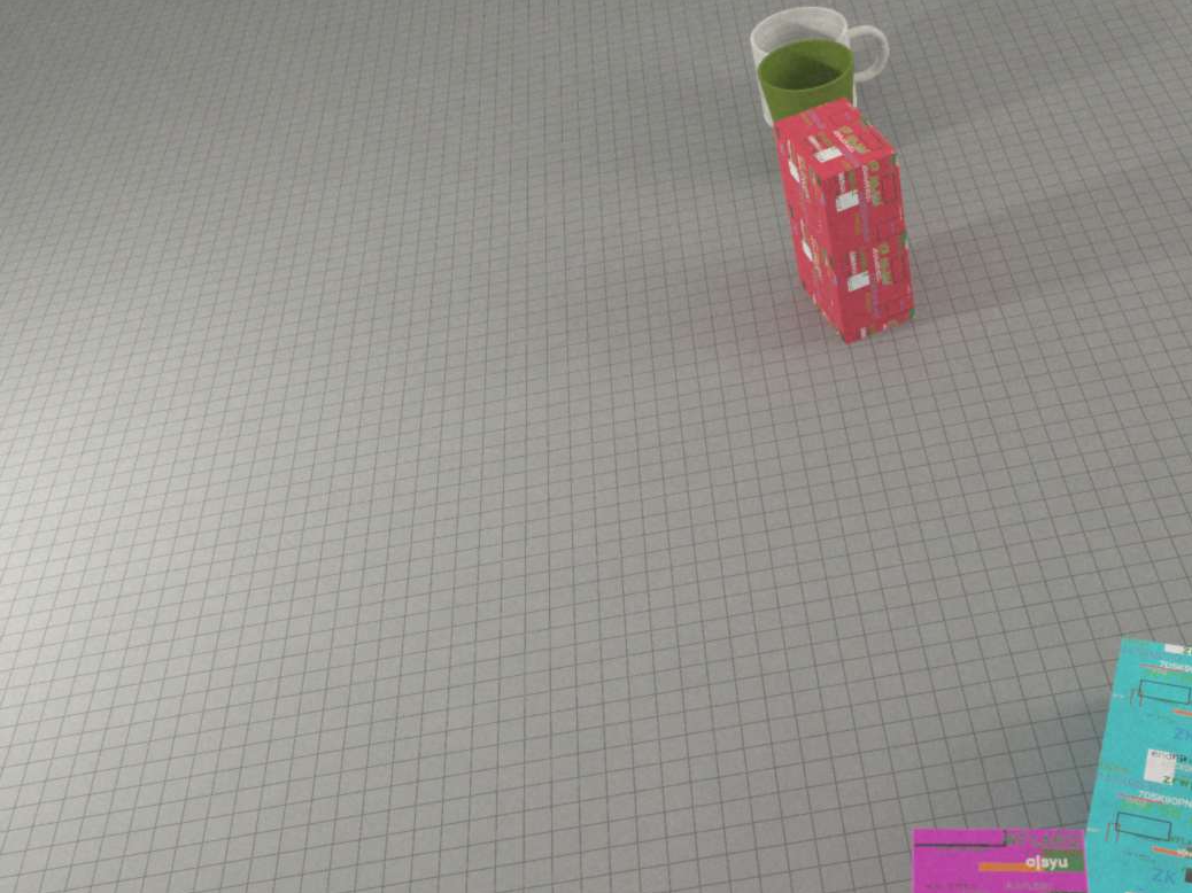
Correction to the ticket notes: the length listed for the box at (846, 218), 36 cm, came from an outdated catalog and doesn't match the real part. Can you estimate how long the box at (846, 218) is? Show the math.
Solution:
Depth ≈ 116.3 cm
Endpoints: (828, 103), (869, 336)
Size in the image = sqrt((869 - 828)^2 + (336 - 103)^2) = 237 px
Focal length ≈ 1500 px
True size = depth * size in the image / focal length = 116.3 * 237 / 1500 = 18.4 cm
